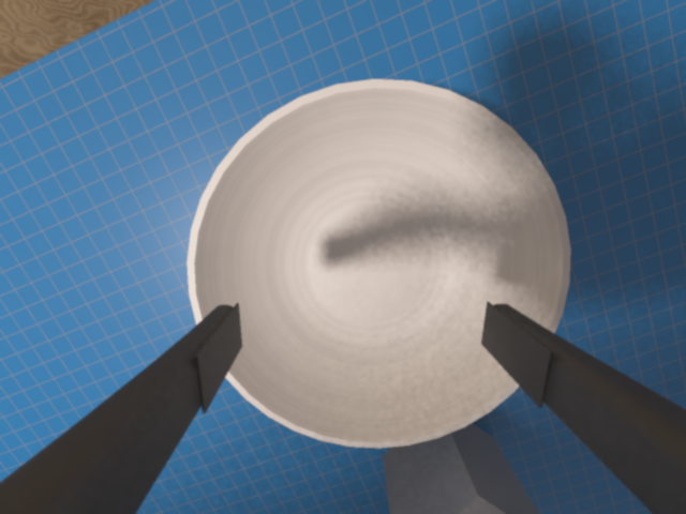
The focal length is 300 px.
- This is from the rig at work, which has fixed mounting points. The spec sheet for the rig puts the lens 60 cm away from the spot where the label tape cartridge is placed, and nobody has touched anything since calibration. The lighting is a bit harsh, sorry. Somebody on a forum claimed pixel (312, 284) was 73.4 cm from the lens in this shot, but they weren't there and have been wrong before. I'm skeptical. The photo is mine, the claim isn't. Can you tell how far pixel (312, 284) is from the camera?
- 16.7 cm
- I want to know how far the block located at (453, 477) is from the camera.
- 14.1 cm
